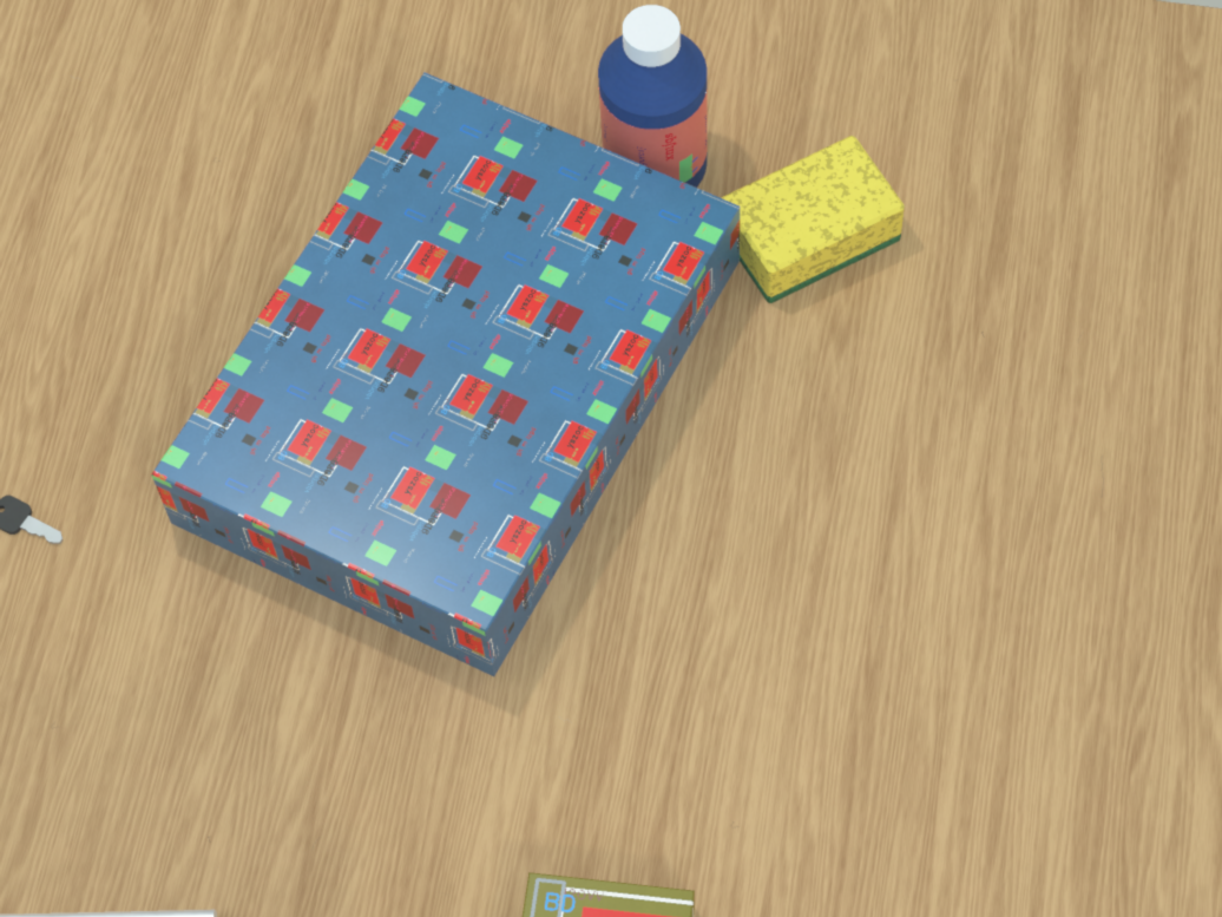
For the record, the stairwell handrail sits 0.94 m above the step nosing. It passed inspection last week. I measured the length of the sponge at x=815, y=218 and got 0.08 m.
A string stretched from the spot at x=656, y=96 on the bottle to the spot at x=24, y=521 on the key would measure 0.35 m.
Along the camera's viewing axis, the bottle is 1.24 m out.
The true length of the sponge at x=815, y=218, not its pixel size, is 0.08 m.
